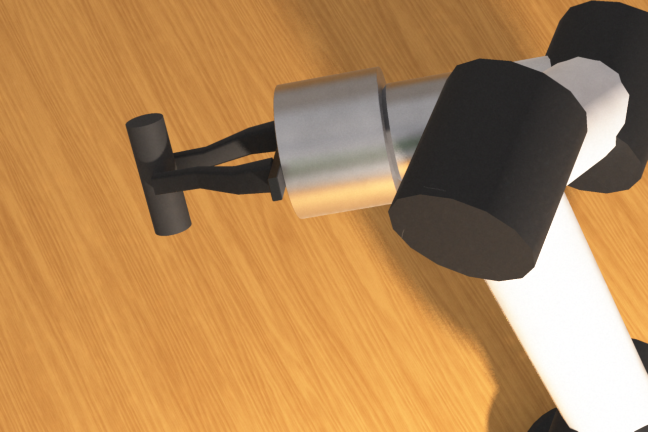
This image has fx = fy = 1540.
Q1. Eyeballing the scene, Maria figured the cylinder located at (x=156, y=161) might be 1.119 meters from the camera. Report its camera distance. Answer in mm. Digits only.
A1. 935

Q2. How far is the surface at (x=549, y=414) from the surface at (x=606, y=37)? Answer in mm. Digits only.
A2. 330

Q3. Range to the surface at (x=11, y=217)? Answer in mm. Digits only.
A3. 1206

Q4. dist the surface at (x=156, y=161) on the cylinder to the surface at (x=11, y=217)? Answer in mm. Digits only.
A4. 308

